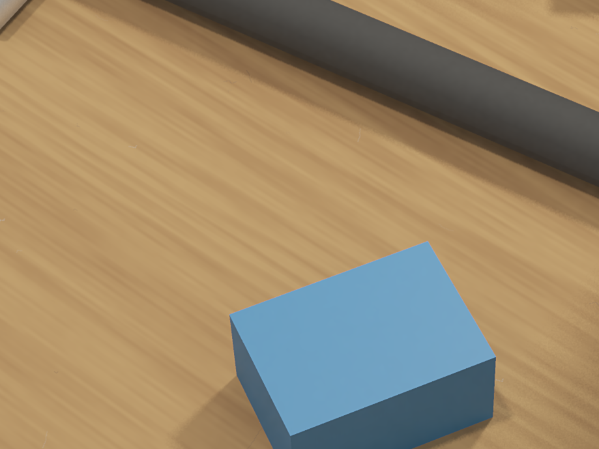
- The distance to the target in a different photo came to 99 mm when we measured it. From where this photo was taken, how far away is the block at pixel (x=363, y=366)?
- Approximately 687 mm
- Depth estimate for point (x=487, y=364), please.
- Approximately 688 mm
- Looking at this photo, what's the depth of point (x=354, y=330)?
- Approximately 695 mm
